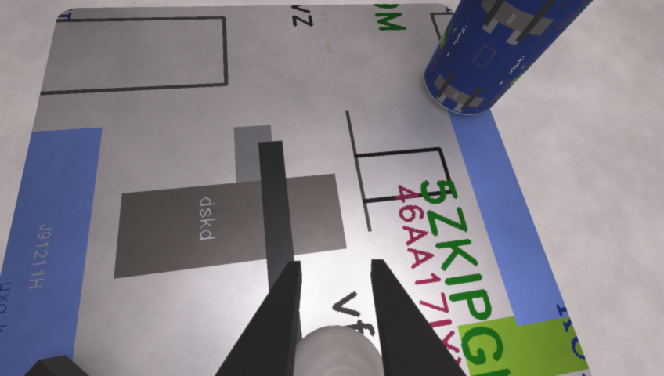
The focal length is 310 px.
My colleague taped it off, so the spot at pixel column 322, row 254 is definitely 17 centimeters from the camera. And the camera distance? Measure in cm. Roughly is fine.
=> 17 centimeters
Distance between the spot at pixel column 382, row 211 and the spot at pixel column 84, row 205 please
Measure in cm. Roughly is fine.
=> 16 centimeters
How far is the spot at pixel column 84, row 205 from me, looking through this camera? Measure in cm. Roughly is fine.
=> 17 centimeters
